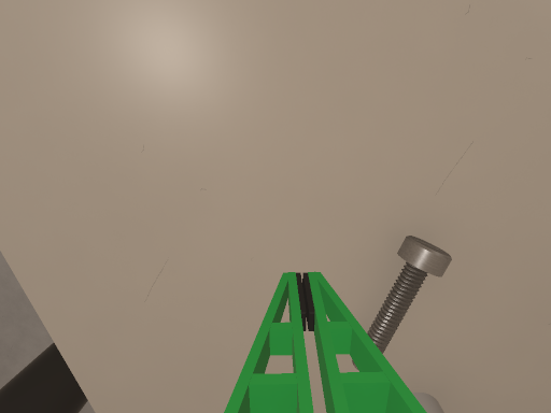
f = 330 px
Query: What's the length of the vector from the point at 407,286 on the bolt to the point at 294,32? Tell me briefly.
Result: Just about 0.133 m.
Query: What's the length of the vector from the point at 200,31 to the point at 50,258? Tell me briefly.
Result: Around 0.145 m, point to point.
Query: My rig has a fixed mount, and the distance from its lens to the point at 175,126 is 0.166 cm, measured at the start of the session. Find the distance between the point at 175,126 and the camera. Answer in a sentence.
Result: Roughly 0.166 m. The 0.166 cm figure must have the wrong number or unit.
